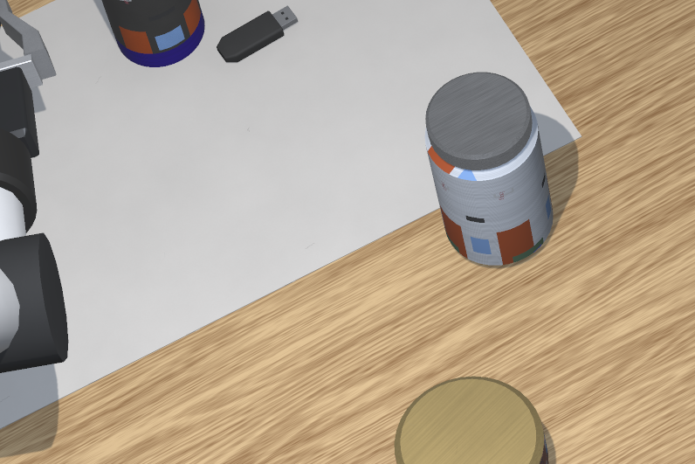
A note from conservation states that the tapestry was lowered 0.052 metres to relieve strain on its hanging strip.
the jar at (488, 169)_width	0.06 metres
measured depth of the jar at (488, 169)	1.83 metres
